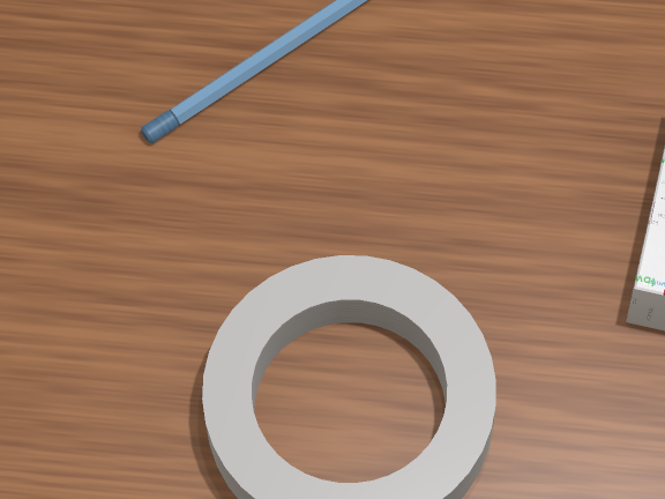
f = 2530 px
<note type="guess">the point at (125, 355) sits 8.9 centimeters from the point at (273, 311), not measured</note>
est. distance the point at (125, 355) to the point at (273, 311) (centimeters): 6.5
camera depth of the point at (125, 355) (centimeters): 101.2
